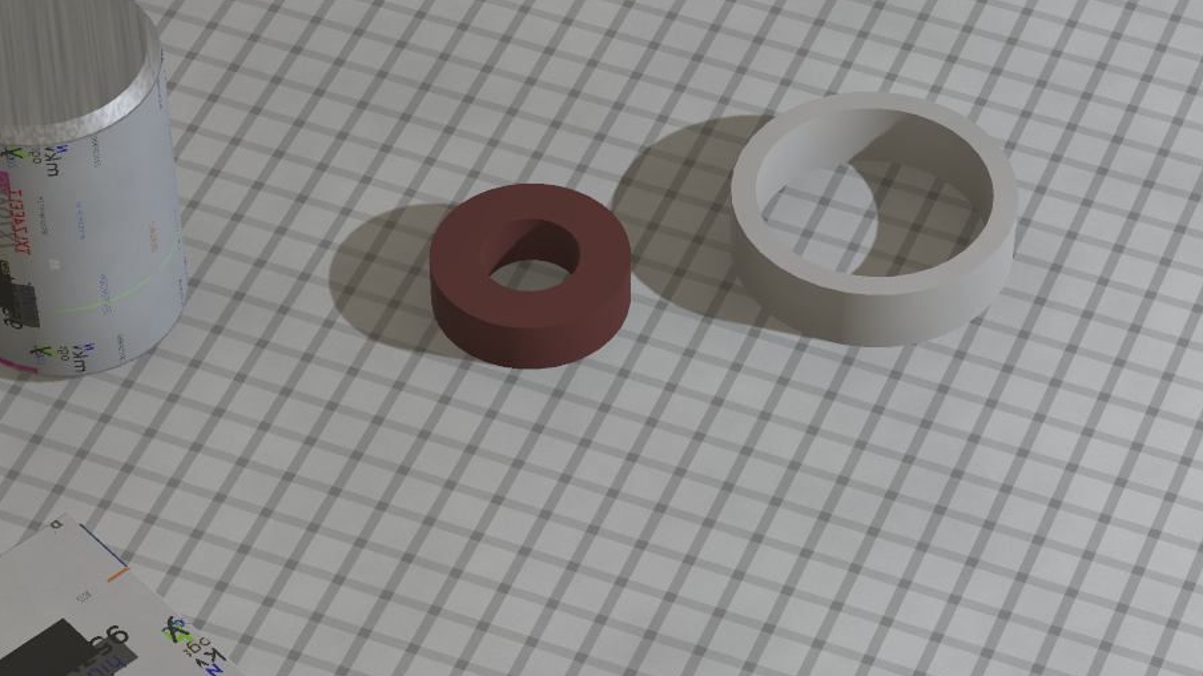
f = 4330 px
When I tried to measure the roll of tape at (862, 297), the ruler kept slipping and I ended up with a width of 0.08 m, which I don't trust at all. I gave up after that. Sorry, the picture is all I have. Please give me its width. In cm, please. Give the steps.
Distance ≈ 137.3 cm
Edge pixels: (731, 219), (1016, 219)
Span in pixels = 1016 - 731 = 285 px
Real span = distance × span in pixels / focal length = 137.3 × 285 / 4330 = 9.0 cm
